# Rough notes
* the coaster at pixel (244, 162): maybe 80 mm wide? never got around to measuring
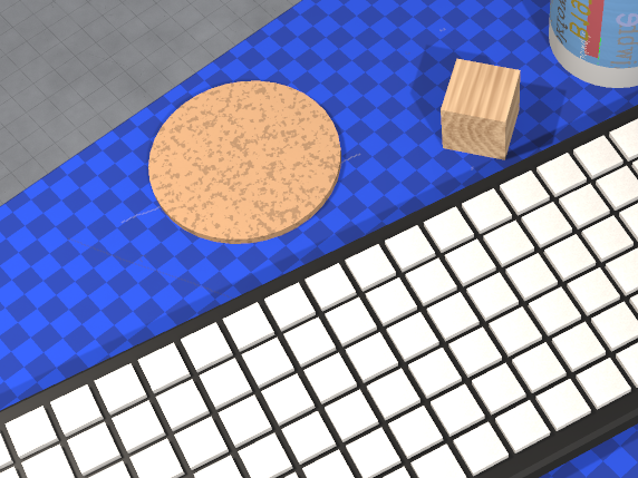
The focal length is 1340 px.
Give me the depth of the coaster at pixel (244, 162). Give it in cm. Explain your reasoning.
True span ~ 8.8 cm
Opposite edges: (148, 162), (340, 162)
Span in the image = 340 - 148 = 192 px
Depth = focal length * true span / span in the image = 1340 * 8.8 / 192 = 61.4 cm
